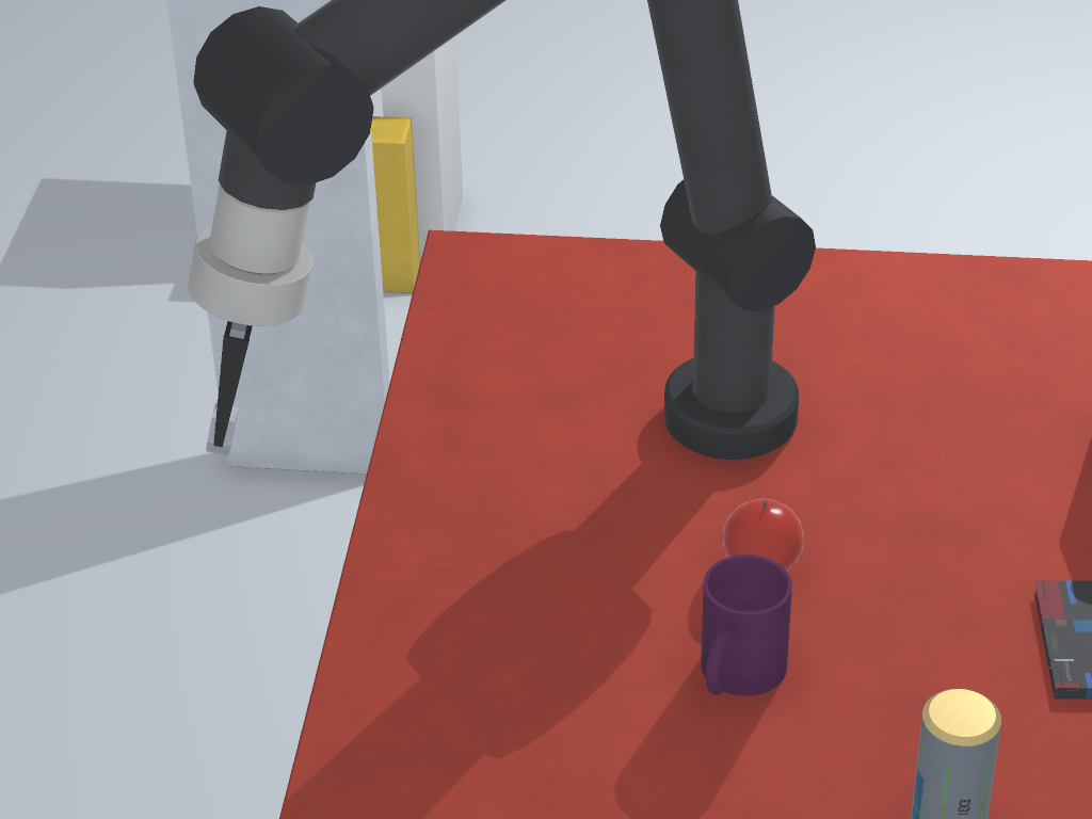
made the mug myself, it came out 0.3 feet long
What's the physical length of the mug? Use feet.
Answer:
0.3
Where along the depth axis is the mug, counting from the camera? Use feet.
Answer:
5.1
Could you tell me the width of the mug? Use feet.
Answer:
0.2
